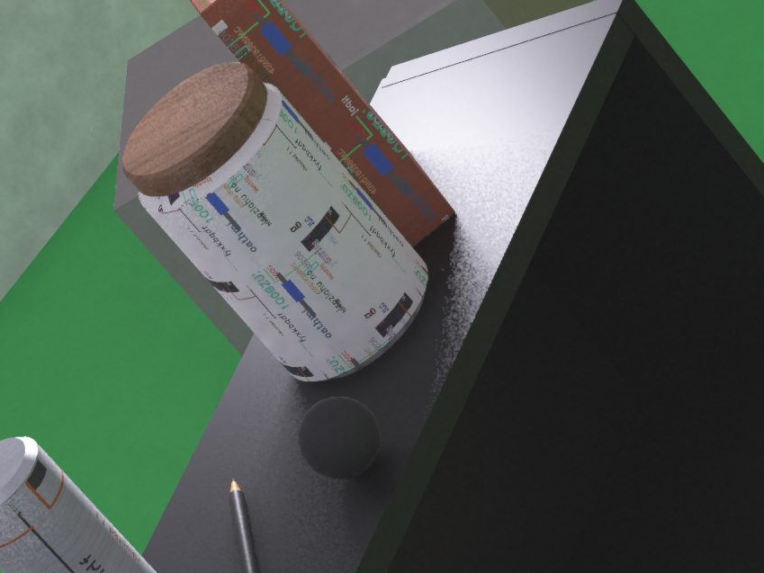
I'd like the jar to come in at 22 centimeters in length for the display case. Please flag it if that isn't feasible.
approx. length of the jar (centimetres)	17
